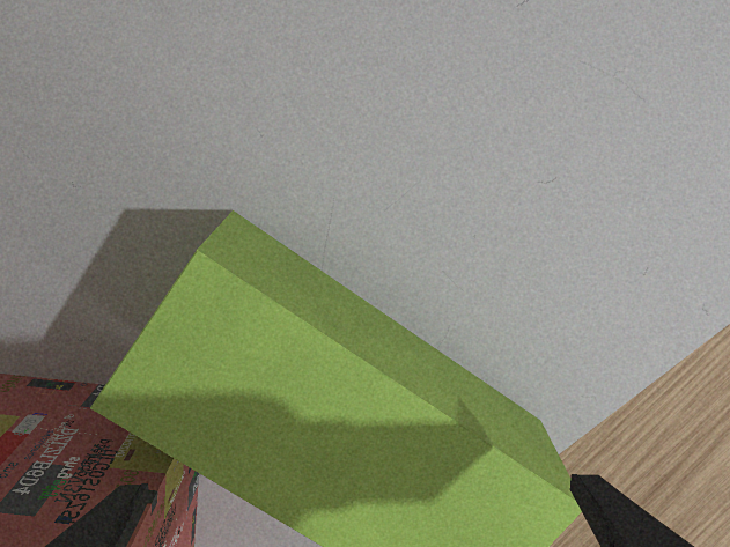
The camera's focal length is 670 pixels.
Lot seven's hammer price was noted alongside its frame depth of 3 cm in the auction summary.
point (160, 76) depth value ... 23 cm.
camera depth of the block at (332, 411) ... 20 cm.
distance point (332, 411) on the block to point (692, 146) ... 15 cm.
